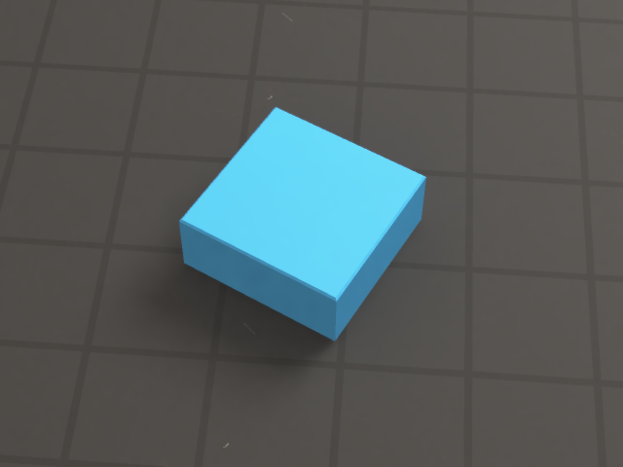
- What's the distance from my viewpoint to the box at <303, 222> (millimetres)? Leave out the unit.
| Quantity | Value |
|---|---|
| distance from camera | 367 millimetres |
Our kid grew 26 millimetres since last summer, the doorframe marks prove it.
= 367
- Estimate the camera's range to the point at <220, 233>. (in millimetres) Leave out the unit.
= 365
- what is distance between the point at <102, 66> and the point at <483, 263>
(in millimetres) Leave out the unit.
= 140
